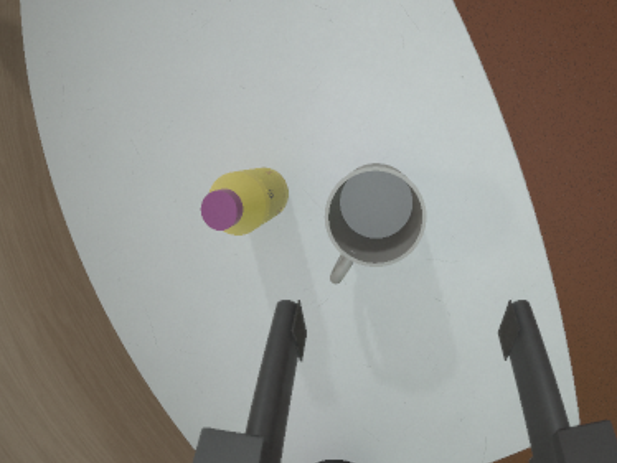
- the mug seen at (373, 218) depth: 36.3 cm
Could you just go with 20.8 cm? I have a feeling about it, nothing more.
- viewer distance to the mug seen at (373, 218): 36.3 cm
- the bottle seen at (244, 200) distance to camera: 28.6 cm
